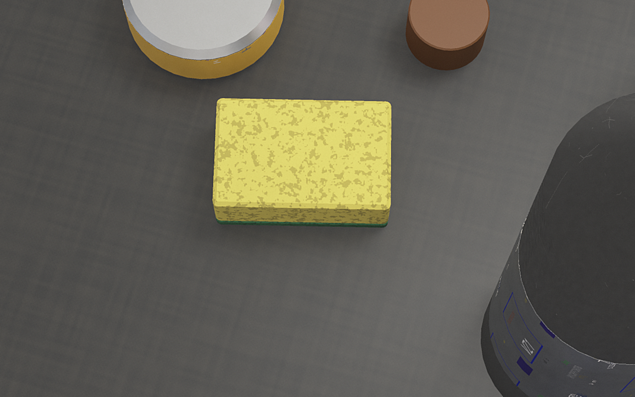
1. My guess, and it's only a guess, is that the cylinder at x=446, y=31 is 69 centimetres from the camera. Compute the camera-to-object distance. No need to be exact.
Approximately 82 centimetres.
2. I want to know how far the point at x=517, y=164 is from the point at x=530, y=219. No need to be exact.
Approximately 21 centimetres.
